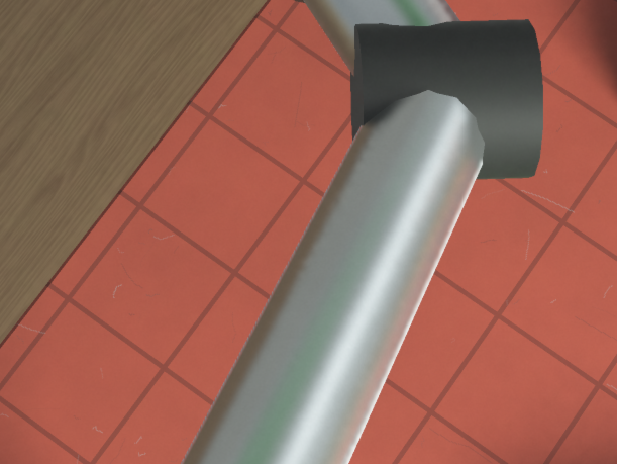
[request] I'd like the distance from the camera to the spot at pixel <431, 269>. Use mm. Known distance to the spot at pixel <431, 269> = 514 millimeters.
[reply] Using the given value, 514 millimeters.
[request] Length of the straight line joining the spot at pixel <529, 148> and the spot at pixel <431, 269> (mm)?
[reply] It comes to 63 millimeters.
